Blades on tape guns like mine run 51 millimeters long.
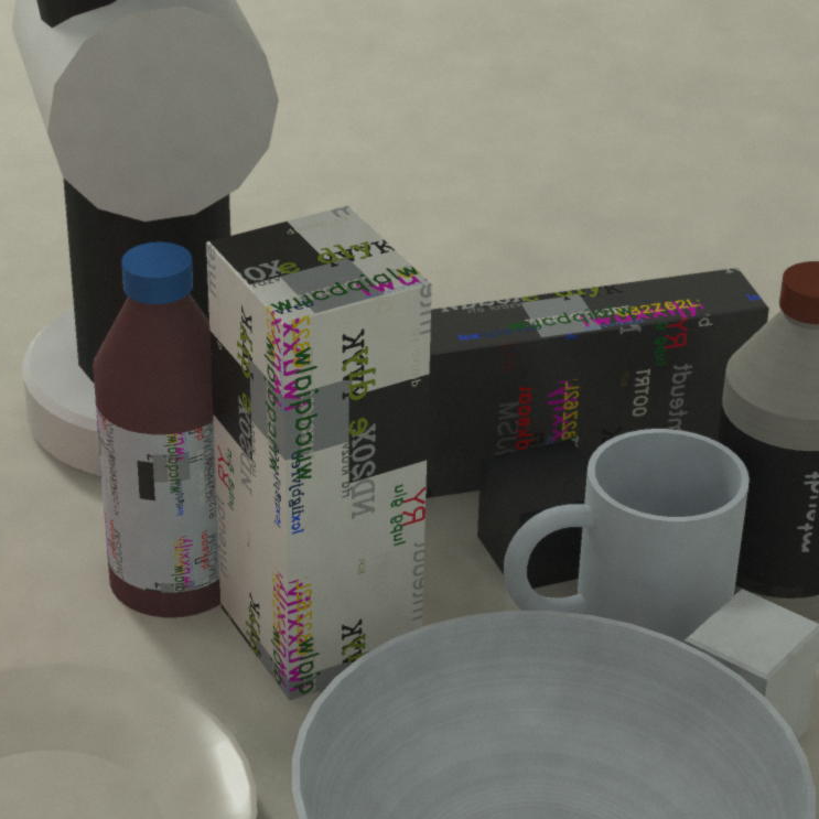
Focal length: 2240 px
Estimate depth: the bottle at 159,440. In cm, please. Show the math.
True size: about 5.1 cm
Endpoints: (98, 432), (213, 428)
Size in pixels = sqrt((213 - 98)^2 + (432 - 428)^2) = 115 px
Depth = focal length * true size / size in pixels = 2240 * 5.1 / 115 = 99.3 cm
